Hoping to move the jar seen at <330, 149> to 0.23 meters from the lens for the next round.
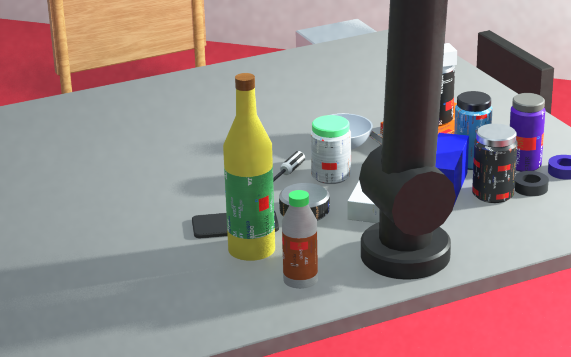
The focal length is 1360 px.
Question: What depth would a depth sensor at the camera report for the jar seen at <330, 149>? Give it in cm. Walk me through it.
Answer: Real size: about 12.0 cm
Edges: (330, 115), (330, 184)
Apparent size = 184 - 115 = 69 px
Depth = focal length * real size / apparent size = 1360 * 12.0 / 69 = 236.5 cm
